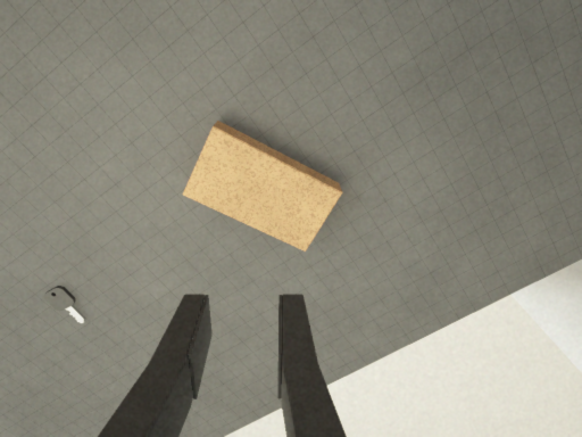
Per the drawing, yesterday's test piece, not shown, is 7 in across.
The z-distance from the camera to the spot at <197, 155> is 10.9 in.
